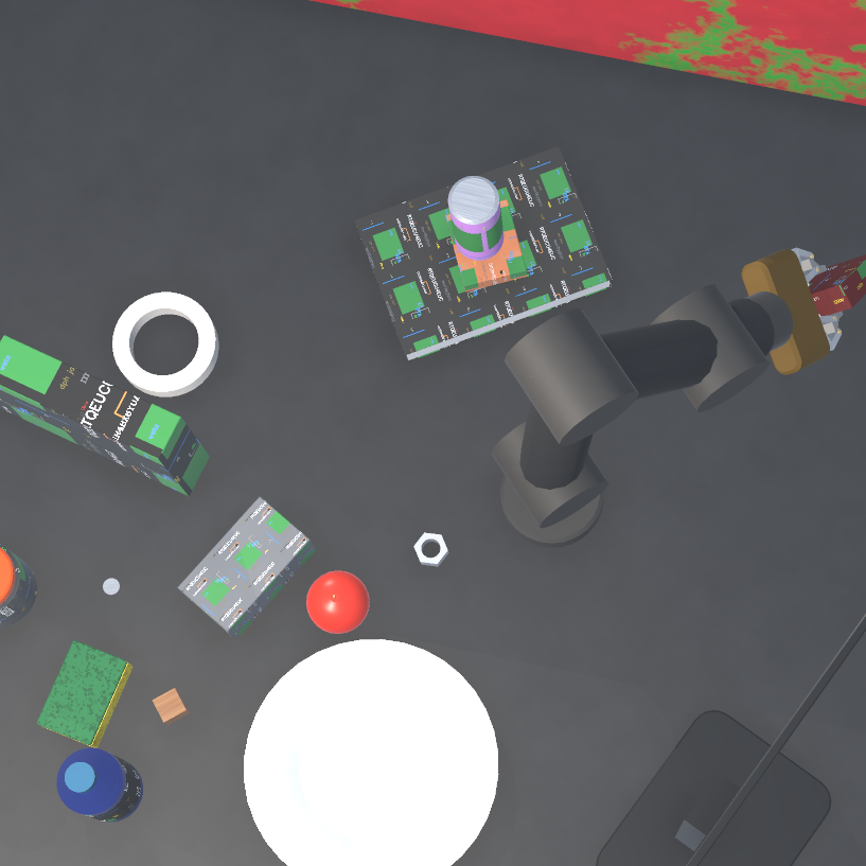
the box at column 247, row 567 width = 0.08m.
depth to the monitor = 2.52m.
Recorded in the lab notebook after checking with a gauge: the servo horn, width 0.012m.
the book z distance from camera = 2.64m.
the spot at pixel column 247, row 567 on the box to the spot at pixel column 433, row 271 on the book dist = 0.38m.
